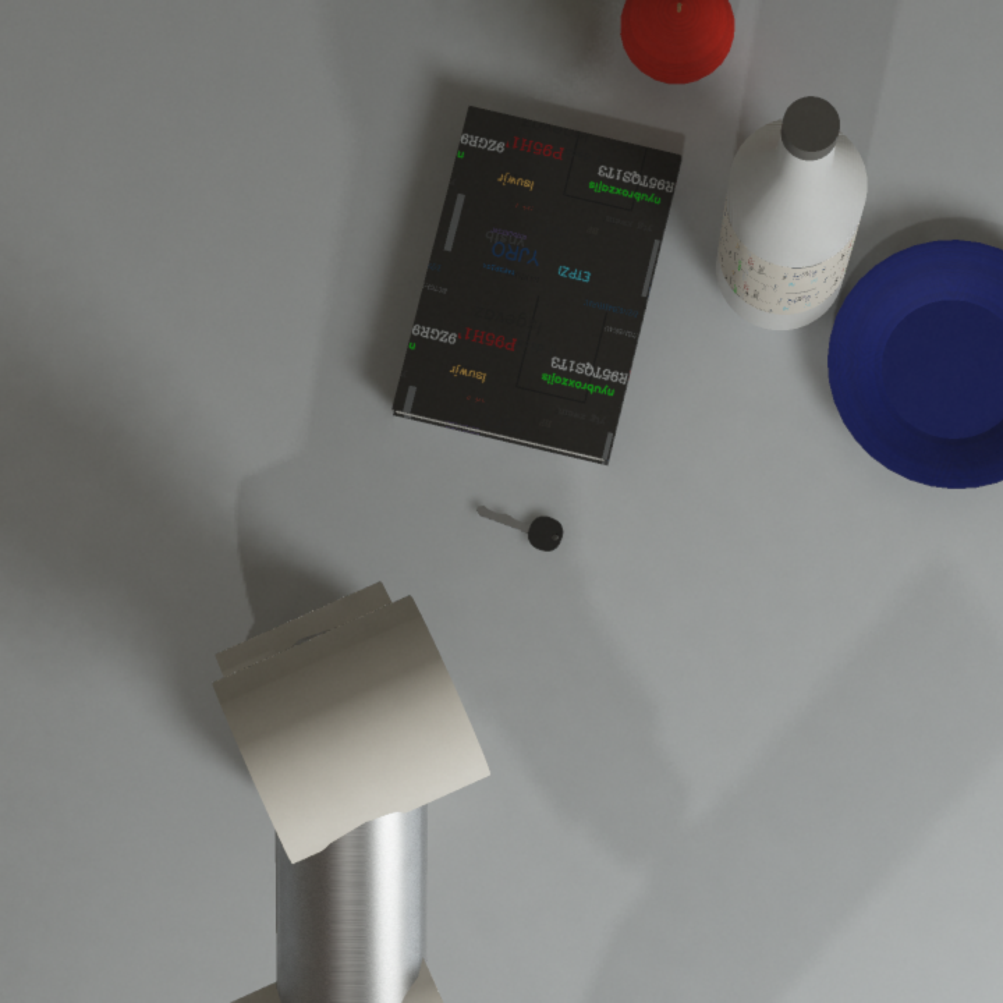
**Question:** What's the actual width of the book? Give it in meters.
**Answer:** 0.13 meters

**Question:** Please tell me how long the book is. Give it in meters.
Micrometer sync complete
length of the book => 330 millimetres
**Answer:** 0.33 meters

